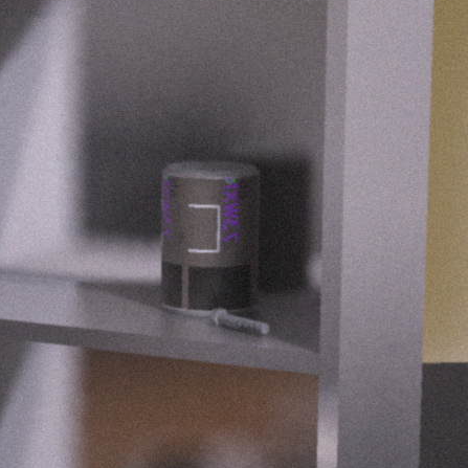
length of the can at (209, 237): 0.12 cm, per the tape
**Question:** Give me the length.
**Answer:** That 0.12 cm doesn't fit this picture. I'd estimate 0.12m.

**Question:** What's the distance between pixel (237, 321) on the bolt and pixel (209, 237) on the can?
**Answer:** About 0.08m.

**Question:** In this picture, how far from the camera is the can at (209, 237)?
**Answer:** About 1.56m.

